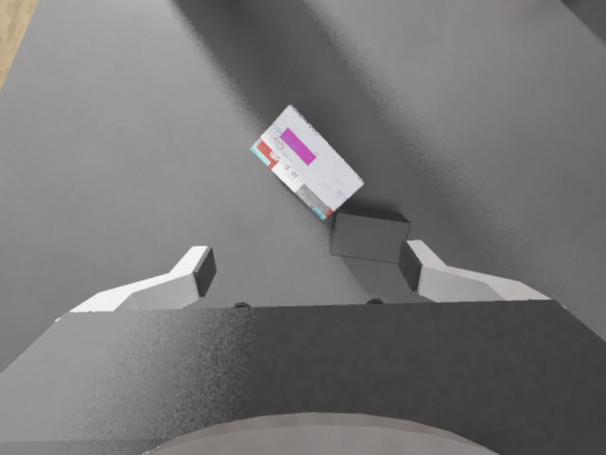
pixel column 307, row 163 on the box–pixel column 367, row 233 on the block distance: 7 centimetres
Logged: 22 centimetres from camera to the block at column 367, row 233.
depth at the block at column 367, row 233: 22 centimetres
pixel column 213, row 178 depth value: 25 centimetres
